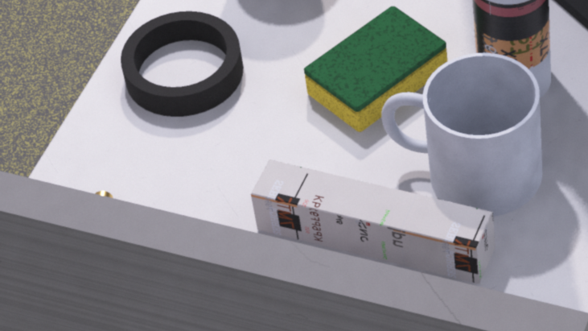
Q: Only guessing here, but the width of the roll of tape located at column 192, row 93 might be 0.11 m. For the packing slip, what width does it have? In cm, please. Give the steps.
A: Distance ≈ 174.8 cm
Edge pixels: (123, 74), (240, 53)
Size in the image = √((240 - 123)² + (74 - 53)²) = 119 px
Focal length ≈ 2150 px
Real size = distance · size in the image / focal length = 174.8 · 119 / 2150 = 9.7 cm
